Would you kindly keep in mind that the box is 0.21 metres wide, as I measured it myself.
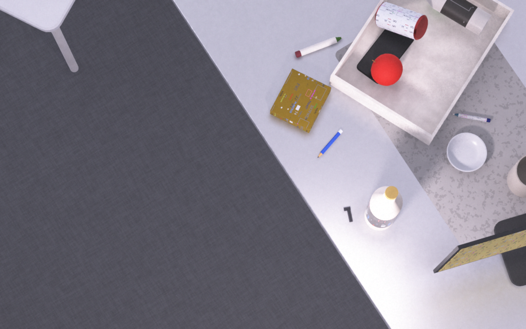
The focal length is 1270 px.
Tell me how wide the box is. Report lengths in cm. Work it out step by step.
Actual size ≈ 21.0 cm, as given
No estimate is needed, so the answer is 21.0 cm.
